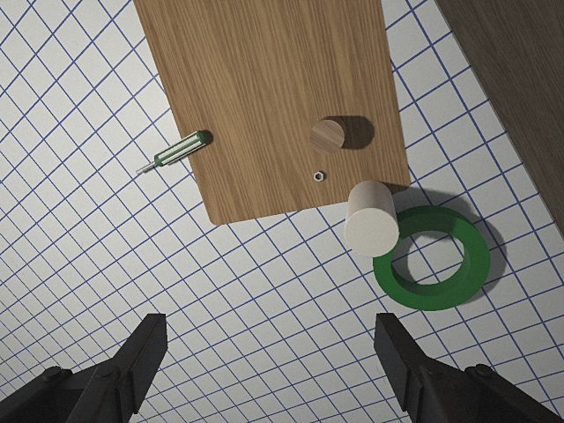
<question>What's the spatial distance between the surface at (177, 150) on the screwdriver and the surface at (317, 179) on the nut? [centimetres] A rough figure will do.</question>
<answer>16</answer>
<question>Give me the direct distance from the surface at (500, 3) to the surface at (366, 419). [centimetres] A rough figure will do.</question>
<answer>100</answer>
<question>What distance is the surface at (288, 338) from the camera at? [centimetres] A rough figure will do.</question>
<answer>47</answer>
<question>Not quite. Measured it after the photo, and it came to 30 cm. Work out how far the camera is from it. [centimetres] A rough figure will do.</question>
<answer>30</answer>
